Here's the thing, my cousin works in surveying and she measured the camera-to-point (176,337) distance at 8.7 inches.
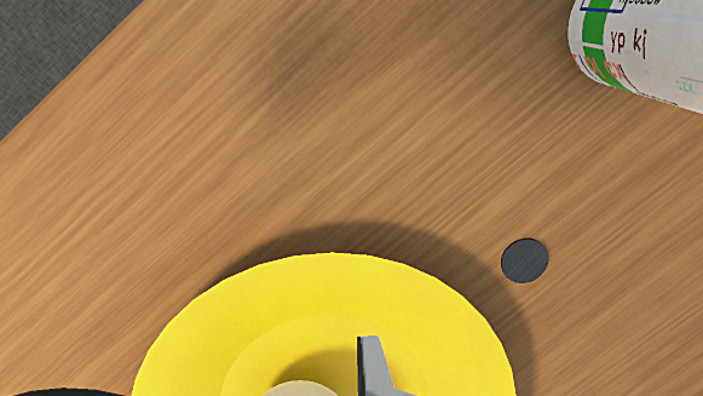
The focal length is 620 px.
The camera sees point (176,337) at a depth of 8.7 inches.
